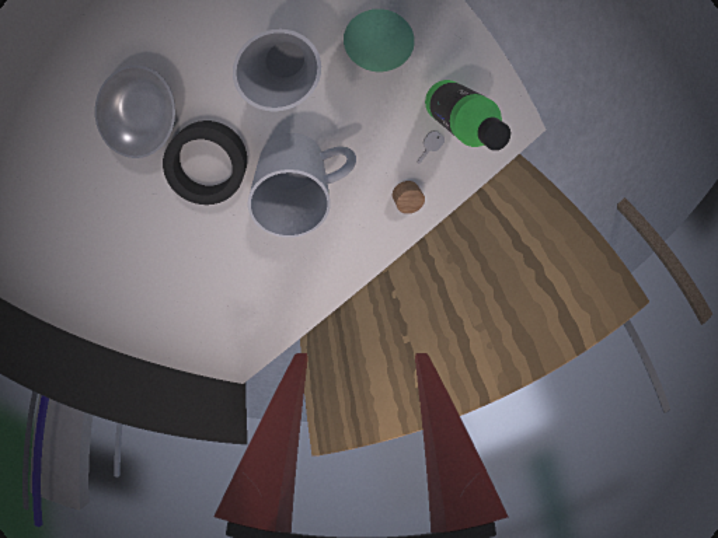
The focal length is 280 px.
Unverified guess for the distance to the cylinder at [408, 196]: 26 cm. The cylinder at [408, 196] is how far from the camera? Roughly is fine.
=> 36 cm
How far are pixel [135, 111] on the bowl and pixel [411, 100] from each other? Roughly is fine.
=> 33 cm
